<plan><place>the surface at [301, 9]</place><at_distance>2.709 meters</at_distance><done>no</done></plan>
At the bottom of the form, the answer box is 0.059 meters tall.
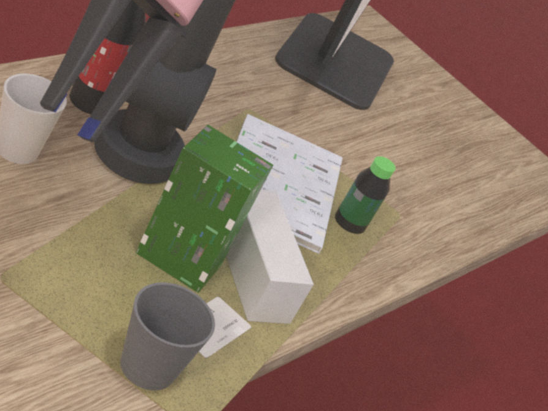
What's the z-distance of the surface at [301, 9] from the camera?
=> 3.475 meters
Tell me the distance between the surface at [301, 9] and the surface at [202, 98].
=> 2.199 meters
